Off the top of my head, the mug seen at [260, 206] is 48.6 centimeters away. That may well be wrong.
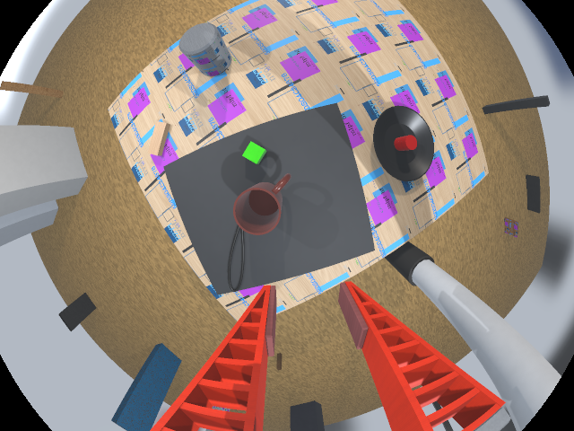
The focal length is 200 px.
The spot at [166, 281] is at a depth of 147.8 centimeters.
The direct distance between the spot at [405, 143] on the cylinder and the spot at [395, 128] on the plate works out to 5.9 centimeters.
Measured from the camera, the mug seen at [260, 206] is 39.1 centimeters away.
